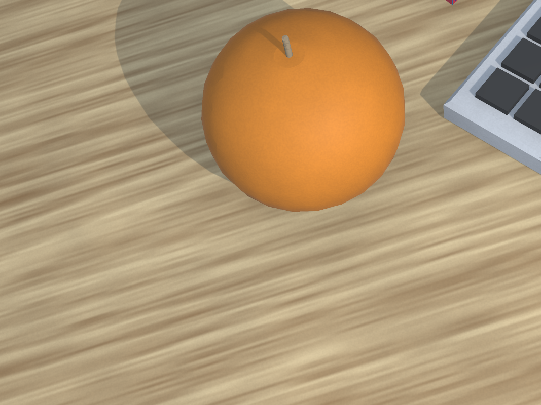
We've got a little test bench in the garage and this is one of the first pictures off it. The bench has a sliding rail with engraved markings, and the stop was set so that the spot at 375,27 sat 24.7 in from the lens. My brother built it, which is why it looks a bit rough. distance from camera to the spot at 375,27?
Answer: 24.7 in
